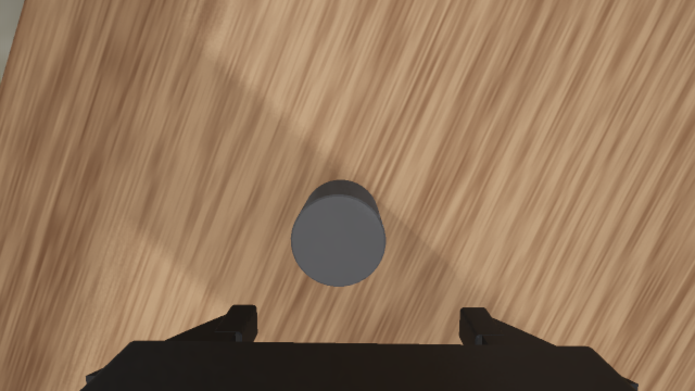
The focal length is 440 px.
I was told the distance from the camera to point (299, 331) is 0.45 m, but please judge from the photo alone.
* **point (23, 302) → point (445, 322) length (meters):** 0.241
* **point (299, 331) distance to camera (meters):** 0.253
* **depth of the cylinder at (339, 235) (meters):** 0.191
